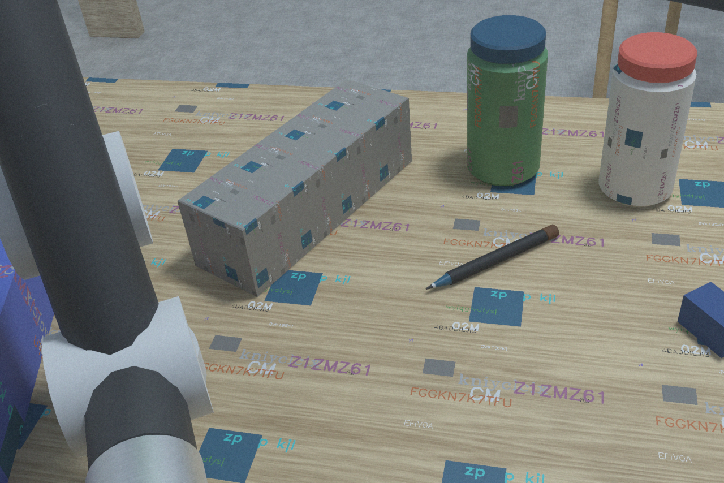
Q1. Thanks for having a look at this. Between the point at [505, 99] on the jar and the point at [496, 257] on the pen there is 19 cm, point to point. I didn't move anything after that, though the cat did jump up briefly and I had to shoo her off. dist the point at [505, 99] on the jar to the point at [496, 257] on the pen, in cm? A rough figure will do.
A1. 19 cm

